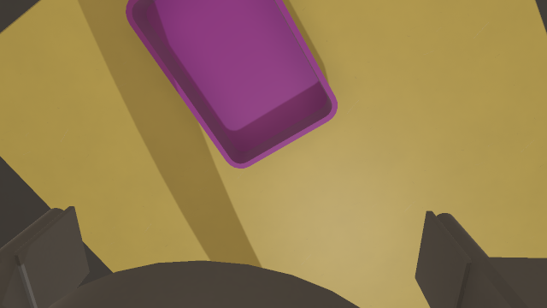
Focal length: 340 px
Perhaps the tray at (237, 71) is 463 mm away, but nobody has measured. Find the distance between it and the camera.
417 mm.

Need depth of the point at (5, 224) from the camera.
1275 mm.

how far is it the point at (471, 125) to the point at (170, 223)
428 mm.

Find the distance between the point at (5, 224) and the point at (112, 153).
1158 mm.

